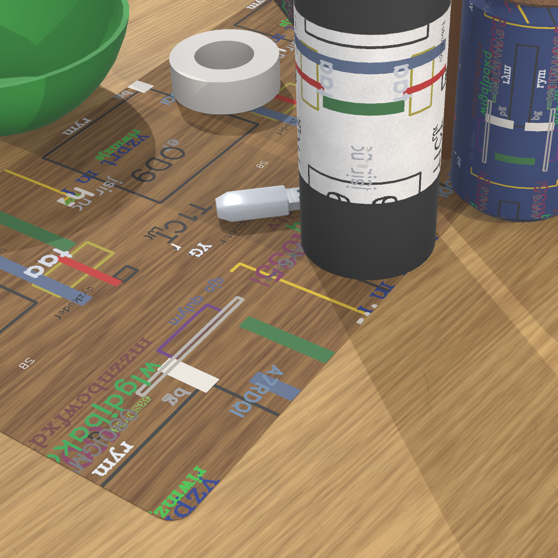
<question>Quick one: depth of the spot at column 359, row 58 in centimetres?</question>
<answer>41.4 cm</answer>
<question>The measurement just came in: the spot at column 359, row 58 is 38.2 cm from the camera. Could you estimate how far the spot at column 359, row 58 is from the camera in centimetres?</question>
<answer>38.2 cm</answer>
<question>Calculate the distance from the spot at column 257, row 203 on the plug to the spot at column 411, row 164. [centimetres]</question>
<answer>8.3 cm</answer>
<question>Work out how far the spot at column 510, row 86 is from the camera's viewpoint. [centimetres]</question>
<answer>42.5 cm</answer>
